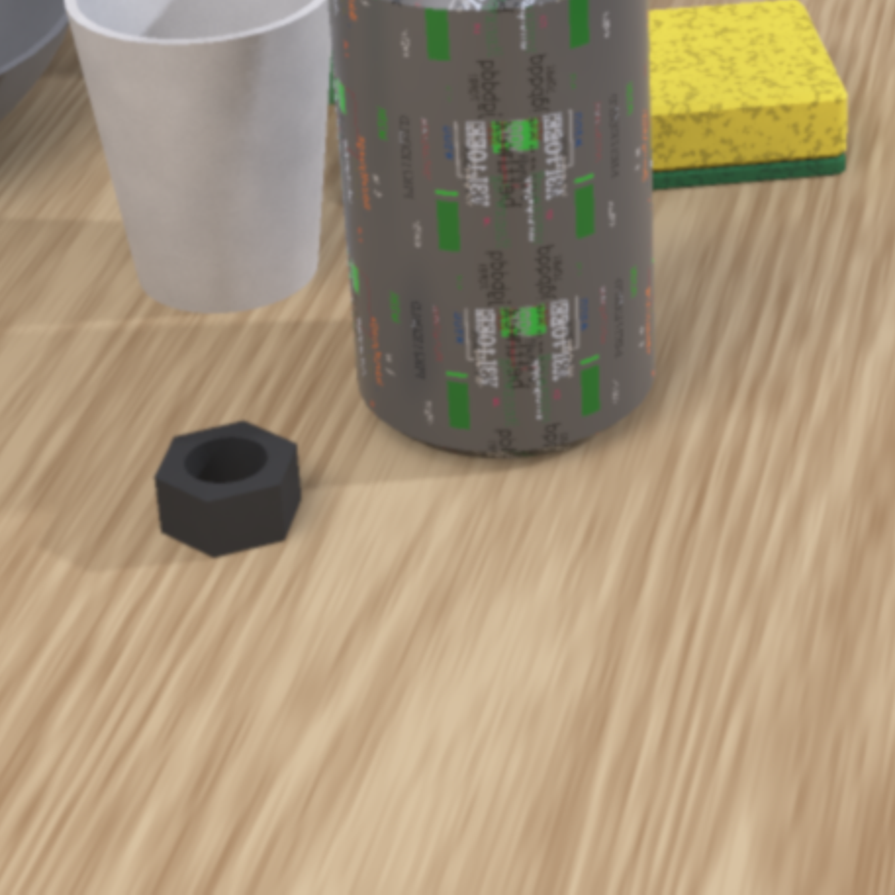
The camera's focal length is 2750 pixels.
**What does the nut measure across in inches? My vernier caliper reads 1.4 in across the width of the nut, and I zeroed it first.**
1.4 in

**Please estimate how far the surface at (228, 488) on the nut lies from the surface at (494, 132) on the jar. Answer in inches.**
approximately 4.4 in

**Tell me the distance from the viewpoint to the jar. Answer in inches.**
approximately 26.6 in

